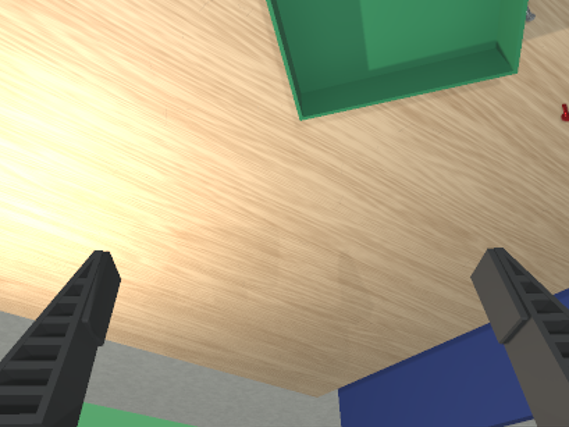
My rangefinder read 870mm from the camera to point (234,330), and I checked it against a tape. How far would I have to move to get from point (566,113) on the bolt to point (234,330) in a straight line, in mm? about 672mm
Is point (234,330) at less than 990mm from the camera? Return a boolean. true
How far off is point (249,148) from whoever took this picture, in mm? about 502mm
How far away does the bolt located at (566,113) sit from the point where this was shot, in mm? about 463mm
